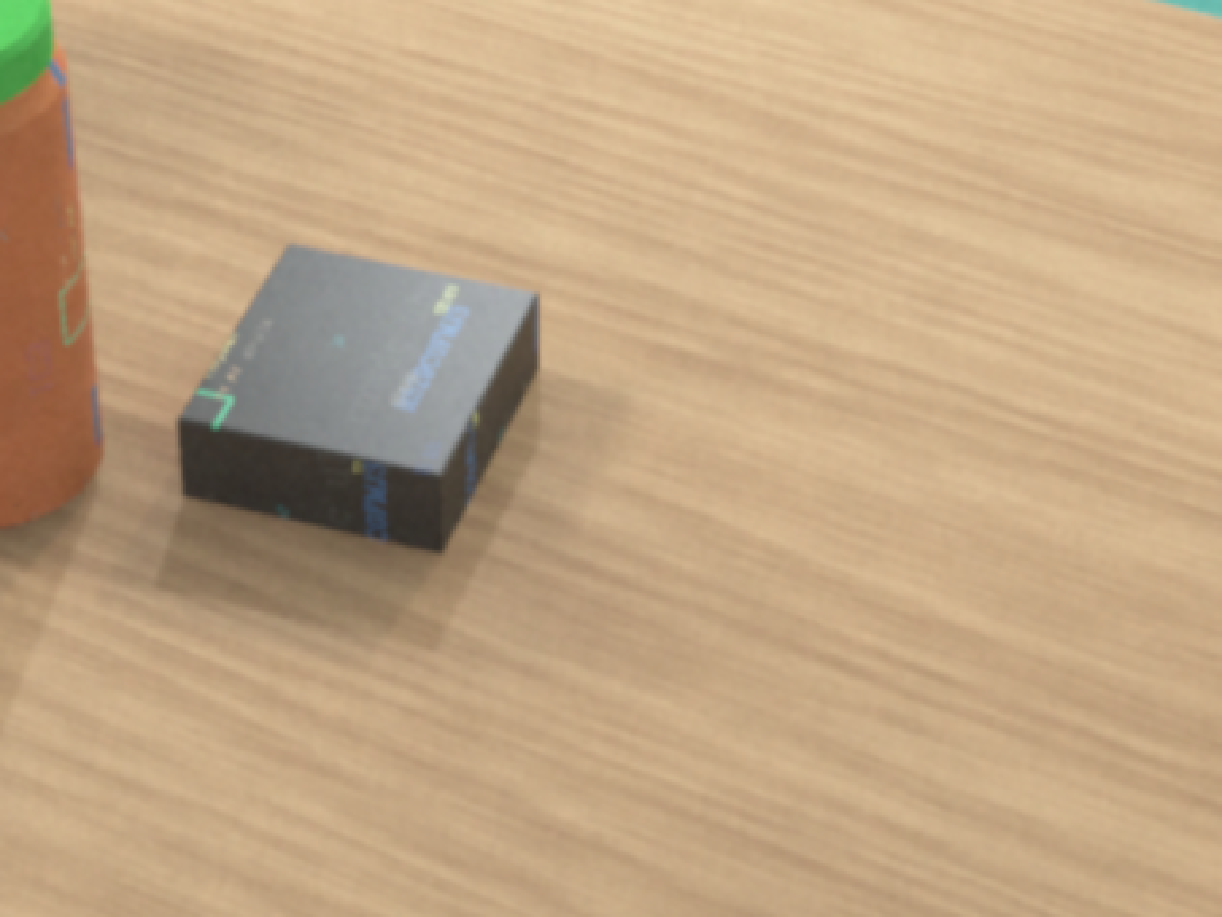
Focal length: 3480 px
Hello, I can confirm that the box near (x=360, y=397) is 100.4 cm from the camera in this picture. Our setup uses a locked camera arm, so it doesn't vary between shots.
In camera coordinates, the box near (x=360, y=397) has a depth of 100.4 cm.
